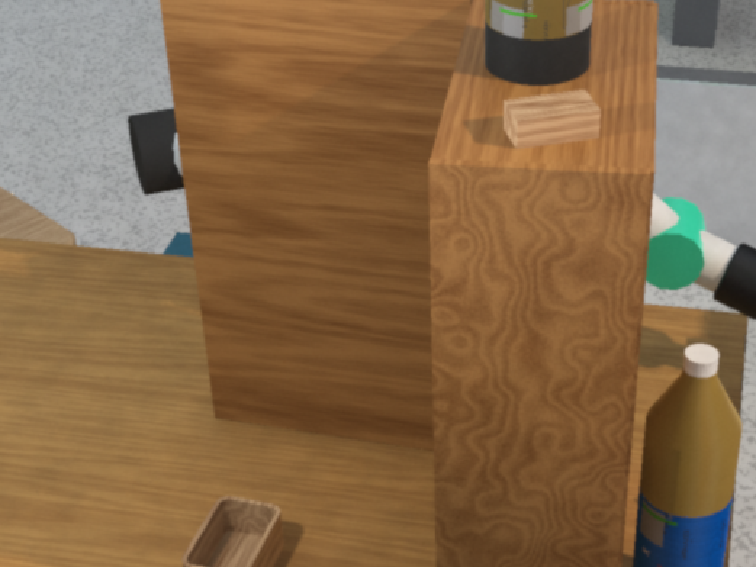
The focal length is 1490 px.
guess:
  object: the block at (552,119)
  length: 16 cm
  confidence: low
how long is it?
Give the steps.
Depth: about 113.4 cm
Edges: (503, 125), (600, 112)
Apparent size = sqrt((600 - 503)^2 + (125 - 112)^2) = 98 px
Real size = depth * apparent size / focal length = 113.4 * 98 / 1490 = 7.5 cm
